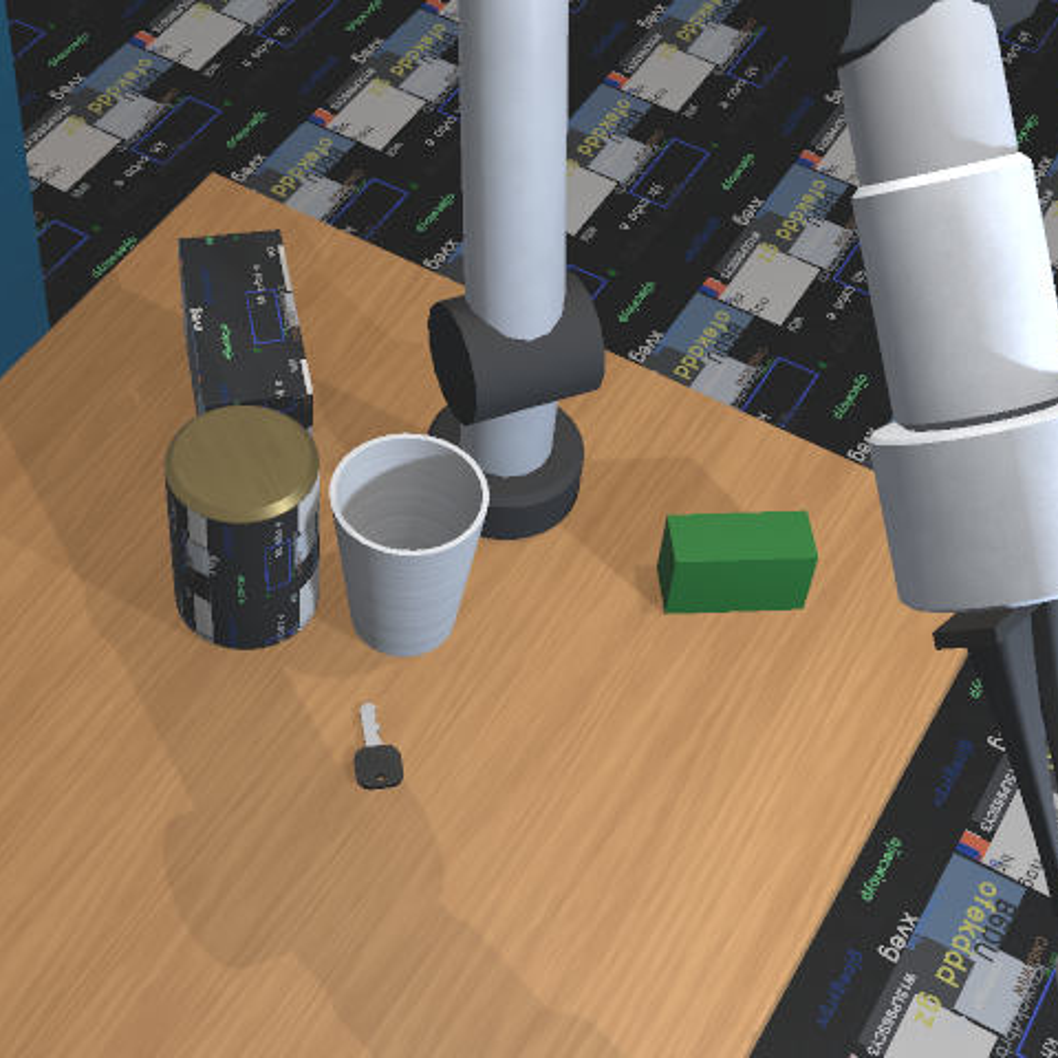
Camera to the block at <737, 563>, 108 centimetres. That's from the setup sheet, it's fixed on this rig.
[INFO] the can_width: 7 centimetres.
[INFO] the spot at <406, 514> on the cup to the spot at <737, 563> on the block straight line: 17 centimetres.
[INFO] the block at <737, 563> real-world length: 8 centimetres.
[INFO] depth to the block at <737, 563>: 108 centimetres.
